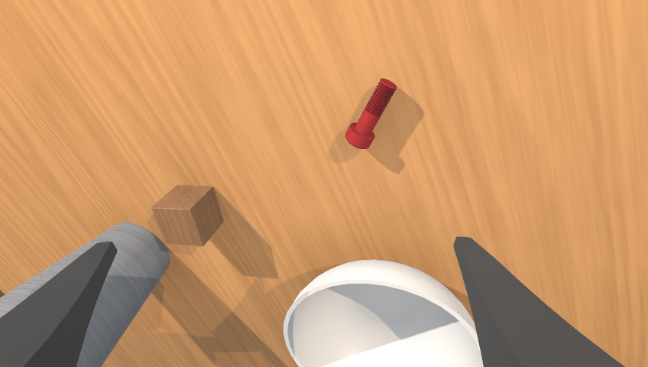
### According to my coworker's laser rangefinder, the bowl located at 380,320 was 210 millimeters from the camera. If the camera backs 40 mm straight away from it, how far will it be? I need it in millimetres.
250 mm

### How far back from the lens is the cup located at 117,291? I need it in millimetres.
~191 mm

